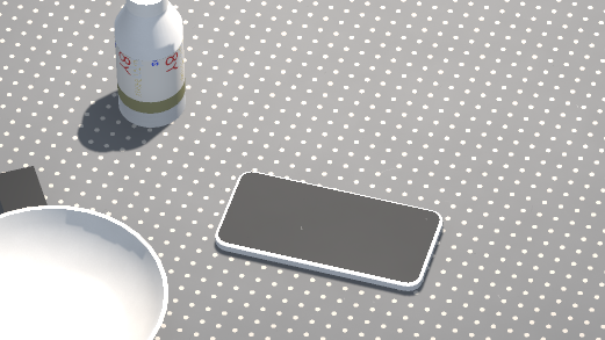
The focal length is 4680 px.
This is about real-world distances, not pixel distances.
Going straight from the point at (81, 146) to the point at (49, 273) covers 0.4 ft.
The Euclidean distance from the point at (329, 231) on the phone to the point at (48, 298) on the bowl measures 0.7 ft.
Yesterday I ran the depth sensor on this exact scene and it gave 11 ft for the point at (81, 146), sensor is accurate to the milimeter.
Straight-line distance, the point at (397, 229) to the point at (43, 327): 0.9 ft.
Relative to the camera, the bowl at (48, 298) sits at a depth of 10.7 ft.
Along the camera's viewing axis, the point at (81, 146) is 11 ft out.
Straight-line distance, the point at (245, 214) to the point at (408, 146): 0.4 ft.
